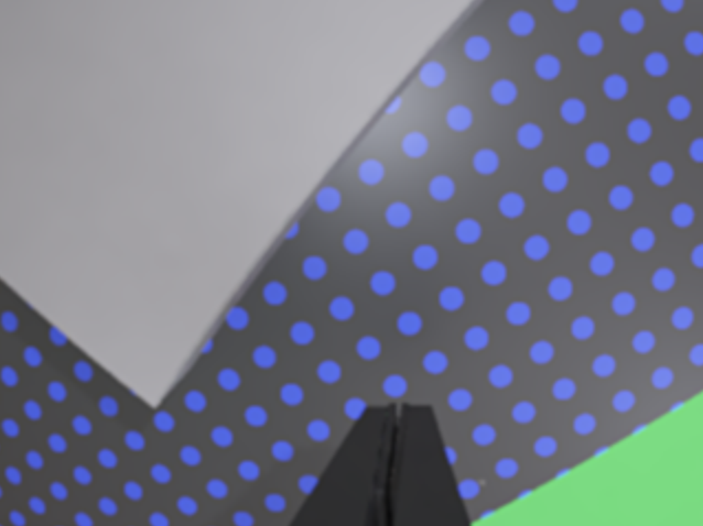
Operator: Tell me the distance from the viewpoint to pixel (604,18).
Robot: It's roughly 14.1 centimetres from the lens.
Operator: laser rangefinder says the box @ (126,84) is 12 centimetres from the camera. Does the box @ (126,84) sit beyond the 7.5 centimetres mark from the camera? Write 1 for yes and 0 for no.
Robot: 1
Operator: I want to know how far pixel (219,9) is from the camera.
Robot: It's 11.5 centimetres away.
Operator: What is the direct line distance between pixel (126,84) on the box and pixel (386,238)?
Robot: I get 6.4 centimetres.
